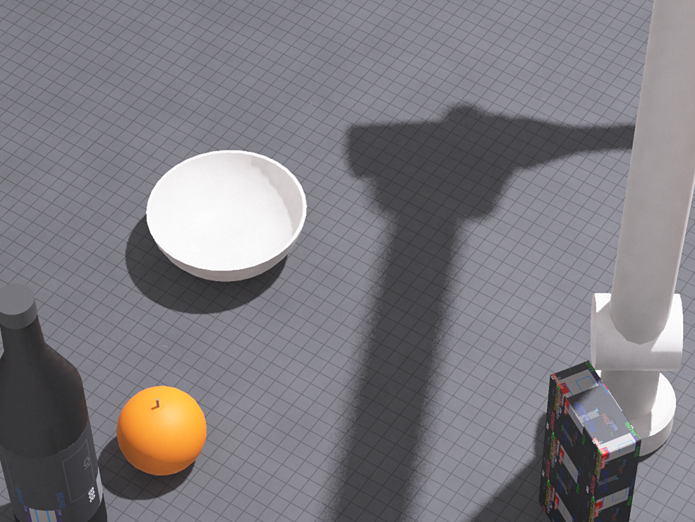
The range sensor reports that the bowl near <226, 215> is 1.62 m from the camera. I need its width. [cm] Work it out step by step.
Depth = 162.0 cm (given)
Edges: (147, 216), (305, 216)
Size in the image = 305 - 147 = 158 px
Focal length ~ 2170 px
Physical size = depth * size in the image / focal length = 162.0 * 158 / 2170 = 11.8 cm
